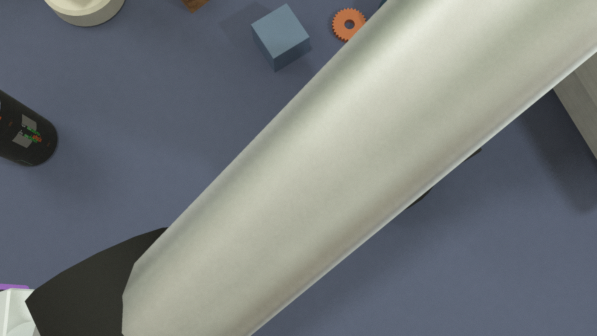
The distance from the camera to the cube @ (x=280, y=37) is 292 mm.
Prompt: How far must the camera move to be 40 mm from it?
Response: 252 mm.

